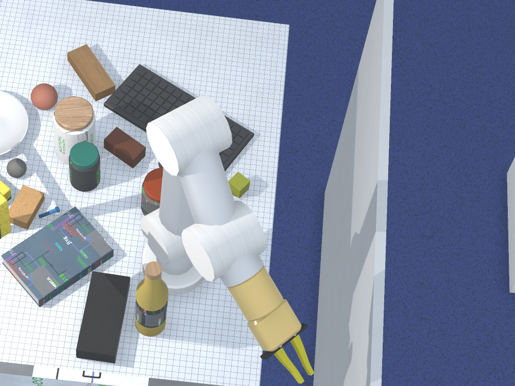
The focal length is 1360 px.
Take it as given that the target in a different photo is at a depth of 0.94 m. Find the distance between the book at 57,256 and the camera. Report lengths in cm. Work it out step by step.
Physical size ~ 18.6 cm
Endpoints: (19, 282), (95, 229)
Apparent size = sqrt((95 - 19)**2 + (282 - 229)**2) = 93 px
Distance = focal length * physical size / apparent size = 1360 * 18.6 / 93 = 272.0 cm
